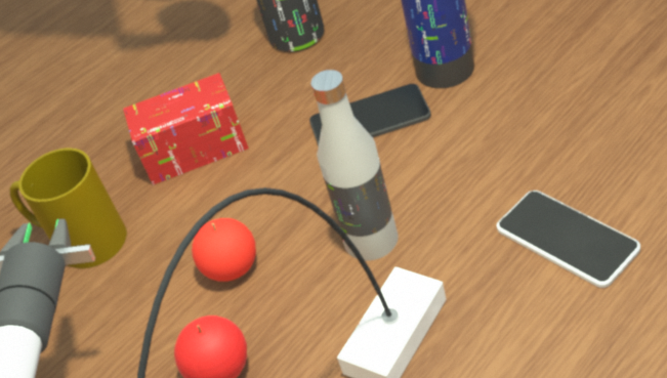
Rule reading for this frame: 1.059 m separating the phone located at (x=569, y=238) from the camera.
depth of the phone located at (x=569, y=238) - 1.059 m
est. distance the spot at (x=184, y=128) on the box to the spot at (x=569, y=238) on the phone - 0.468 m
